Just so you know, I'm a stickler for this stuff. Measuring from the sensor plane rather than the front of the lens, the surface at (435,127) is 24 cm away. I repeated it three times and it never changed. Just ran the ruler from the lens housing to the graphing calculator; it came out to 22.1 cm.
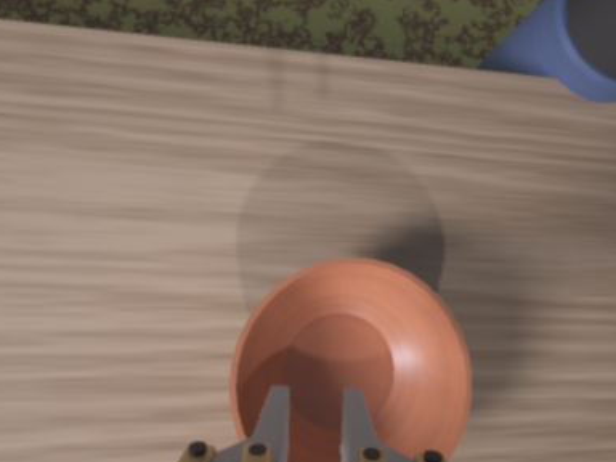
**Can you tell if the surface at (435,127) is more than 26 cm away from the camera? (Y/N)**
N

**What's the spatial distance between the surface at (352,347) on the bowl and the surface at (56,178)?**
A straight line from the surface at (352,347) on the bowl to the surface at (56,178) would be 15.8 cm long.

